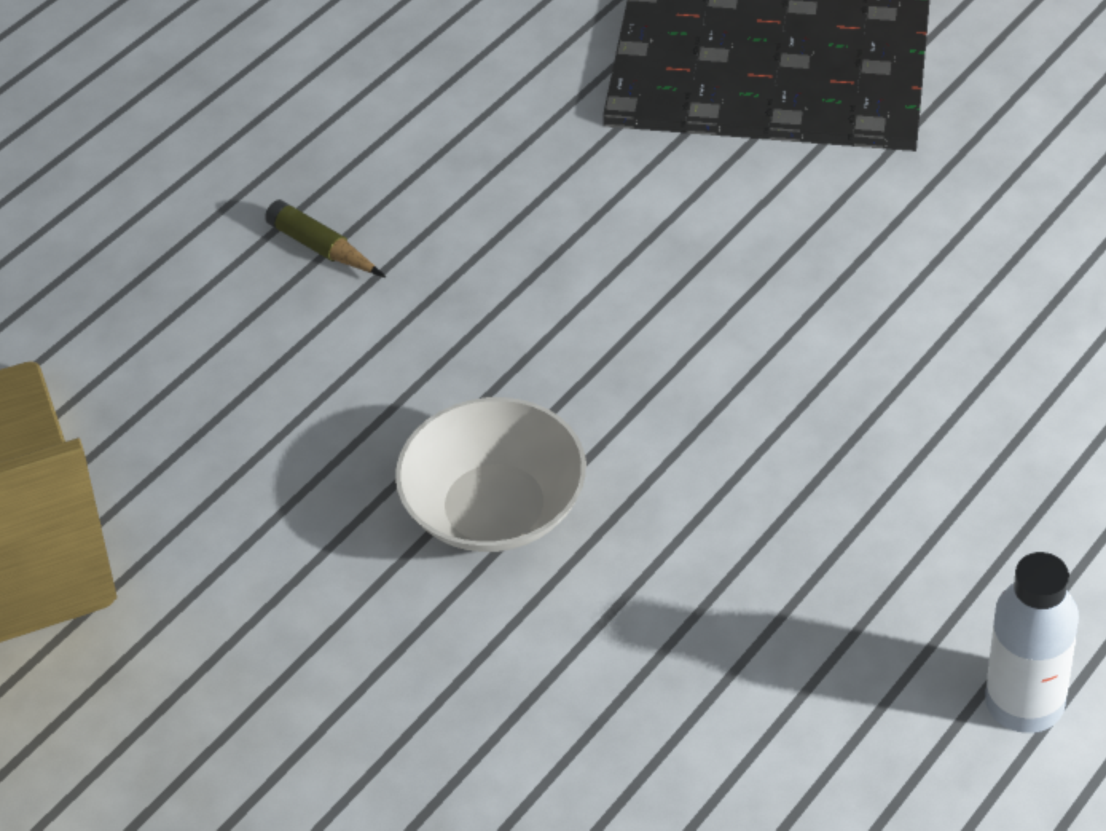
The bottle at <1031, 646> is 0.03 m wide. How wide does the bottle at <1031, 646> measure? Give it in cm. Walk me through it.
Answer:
Physical size = 3.0 cm, as given
So the width is 3.0 cm.
